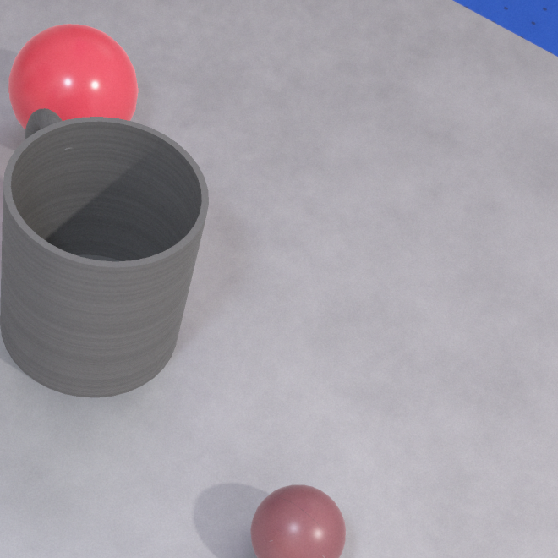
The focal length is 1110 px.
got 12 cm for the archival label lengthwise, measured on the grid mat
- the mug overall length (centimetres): 12.5
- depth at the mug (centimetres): 53.1
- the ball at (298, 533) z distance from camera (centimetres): 44.4
